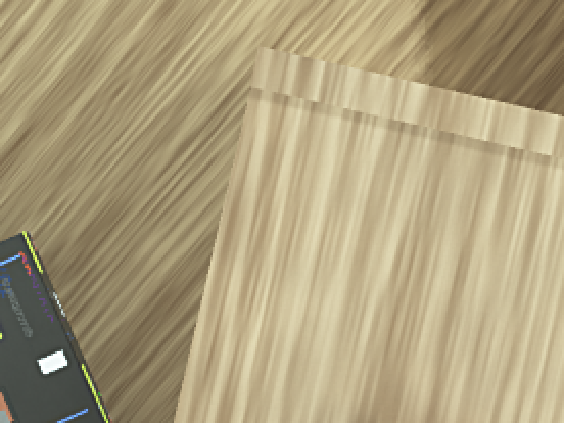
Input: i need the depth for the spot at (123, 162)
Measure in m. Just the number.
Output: 1.84
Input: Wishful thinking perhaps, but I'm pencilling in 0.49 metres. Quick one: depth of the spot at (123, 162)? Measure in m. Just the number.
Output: 1.84
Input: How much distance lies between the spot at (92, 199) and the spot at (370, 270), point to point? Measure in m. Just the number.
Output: 0.36
